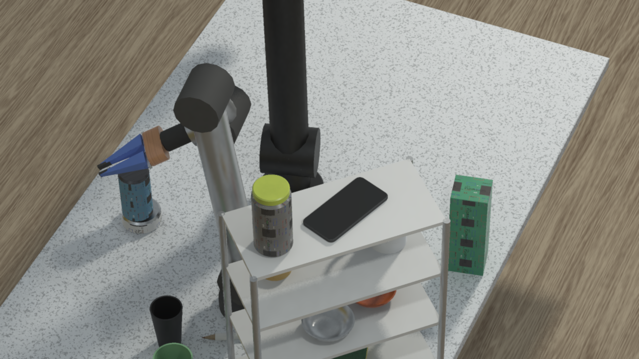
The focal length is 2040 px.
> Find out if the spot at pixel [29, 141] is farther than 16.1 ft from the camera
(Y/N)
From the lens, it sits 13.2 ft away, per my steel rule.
N
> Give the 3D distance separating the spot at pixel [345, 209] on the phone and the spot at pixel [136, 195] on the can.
~1.6 ft
